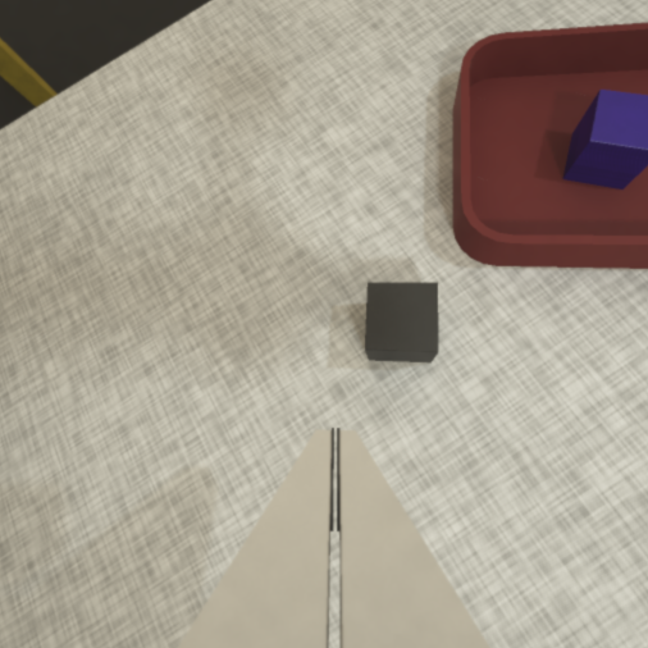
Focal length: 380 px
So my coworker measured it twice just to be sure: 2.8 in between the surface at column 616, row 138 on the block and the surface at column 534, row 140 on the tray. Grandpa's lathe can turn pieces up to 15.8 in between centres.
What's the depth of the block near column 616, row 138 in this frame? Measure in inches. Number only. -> 10.2
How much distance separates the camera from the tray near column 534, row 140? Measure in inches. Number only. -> 12.6
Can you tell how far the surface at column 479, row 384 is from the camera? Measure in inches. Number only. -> 11.1
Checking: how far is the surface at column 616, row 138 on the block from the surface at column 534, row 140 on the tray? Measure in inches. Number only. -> 2.8
